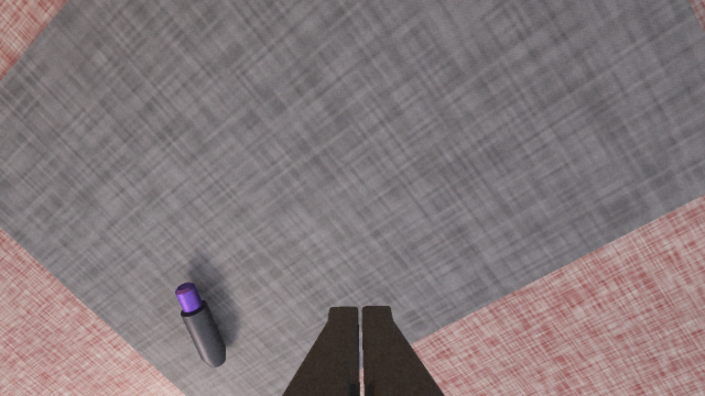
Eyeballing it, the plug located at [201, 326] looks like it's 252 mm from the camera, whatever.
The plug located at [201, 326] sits 230 mm from the camera.
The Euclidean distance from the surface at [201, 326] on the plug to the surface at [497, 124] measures 175 mm.
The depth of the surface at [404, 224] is 207 mm.
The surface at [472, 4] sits 167 mm from the camera.
